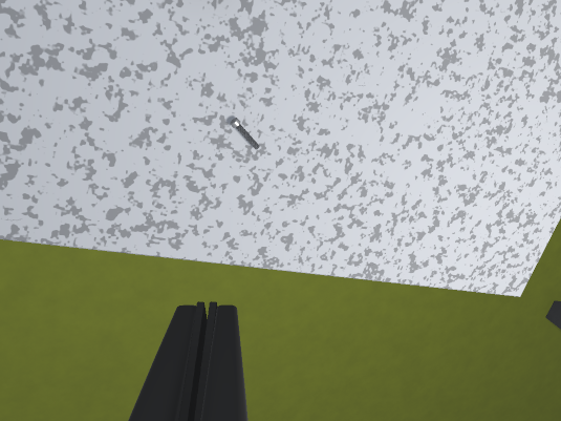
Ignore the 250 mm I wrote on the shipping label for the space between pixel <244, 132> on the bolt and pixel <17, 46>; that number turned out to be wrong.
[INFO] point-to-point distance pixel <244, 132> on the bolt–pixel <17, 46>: 206 mm
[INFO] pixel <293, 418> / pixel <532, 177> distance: 1389 mm
